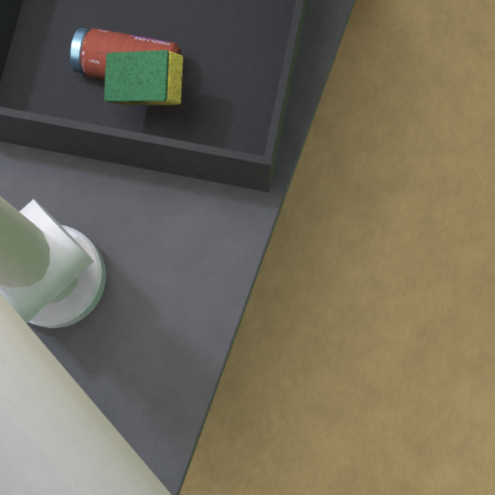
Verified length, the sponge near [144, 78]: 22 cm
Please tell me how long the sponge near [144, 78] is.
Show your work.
True size ≈ 22.0 cm (as stated)
No estimate is needed, so the answer is 22.0 cm.
